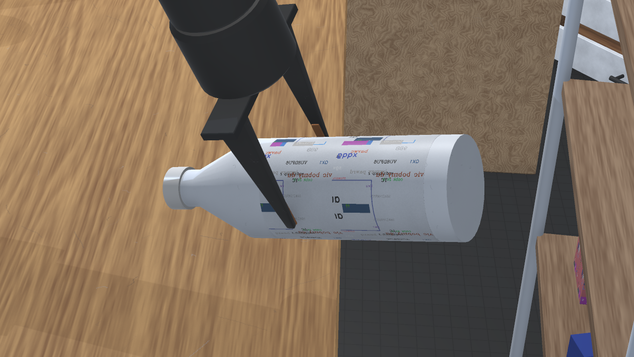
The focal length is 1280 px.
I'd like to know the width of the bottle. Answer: 66 millimetres, roughly.
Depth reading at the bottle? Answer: Approximately 804 millimetres.
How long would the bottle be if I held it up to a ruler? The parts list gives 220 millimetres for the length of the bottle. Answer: It's 220 millimetres long.
